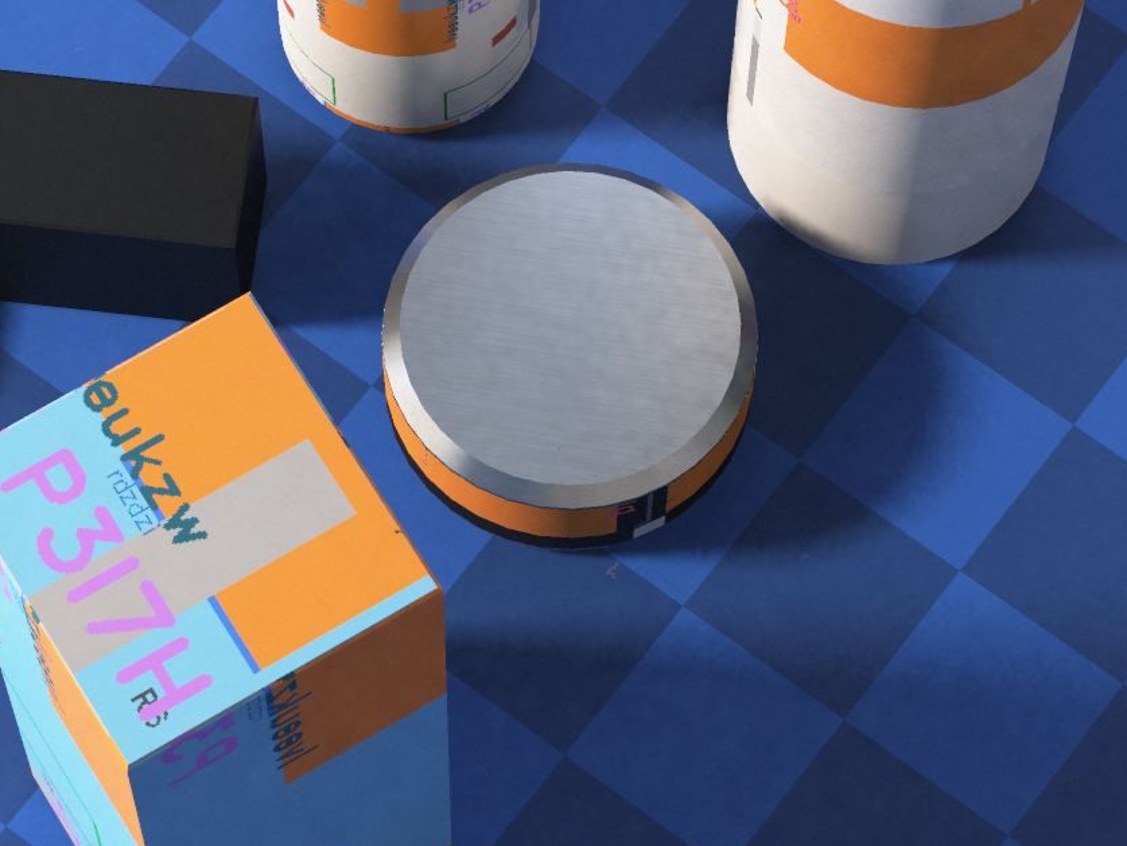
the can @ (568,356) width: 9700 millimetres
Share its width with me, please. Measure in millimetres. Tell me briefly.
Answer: That 9700 millimetres doesn't fit this picture. I'd estimate 84 millimetres.
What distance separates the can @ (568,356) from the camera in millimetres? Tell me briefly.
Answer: The camera is 1076 millimetres from the can @ (568,356).
